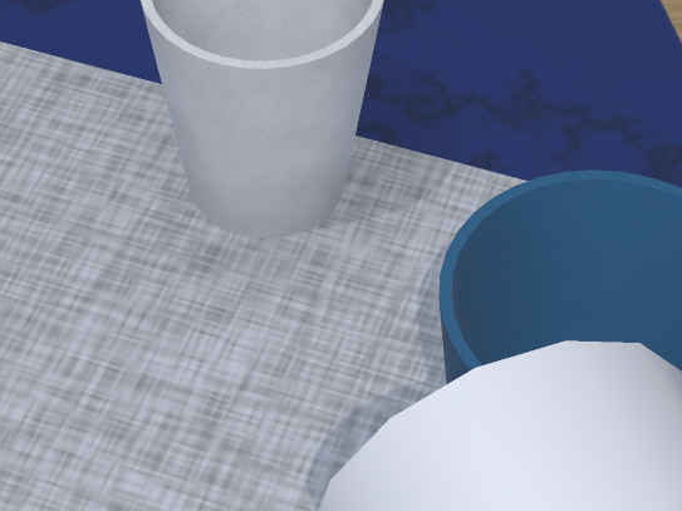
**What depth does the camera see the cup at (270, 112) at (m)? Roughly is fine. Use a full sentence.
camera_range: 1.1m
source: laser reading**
The camera sees the cup at (270, 112) at a depth of 1.1m.

